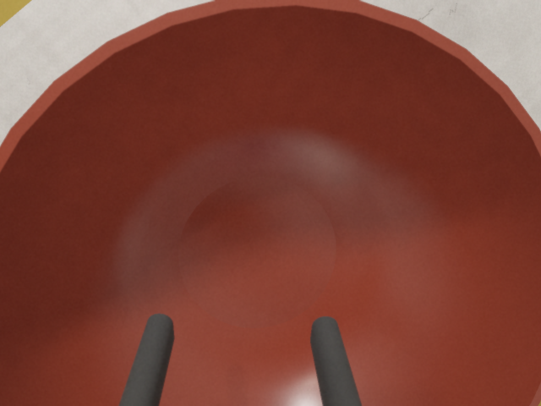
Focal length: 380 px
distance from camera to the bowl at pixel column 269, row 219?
17.2cm from the camera.
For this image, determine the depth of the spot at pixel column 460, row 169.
Roughly 14cm.
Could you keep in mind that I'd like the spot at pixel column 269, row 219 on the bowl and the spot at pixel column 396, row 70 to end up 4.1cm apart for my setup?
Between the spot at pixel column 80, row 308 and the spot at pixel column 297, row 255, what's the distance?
Just about 9.4cm.
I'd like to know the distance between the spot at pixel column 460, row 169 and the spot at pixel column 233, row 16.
It's about 9.6cm.
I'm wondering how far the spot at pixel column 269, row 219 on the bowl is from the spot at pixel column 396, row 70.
Around 8.1cm.
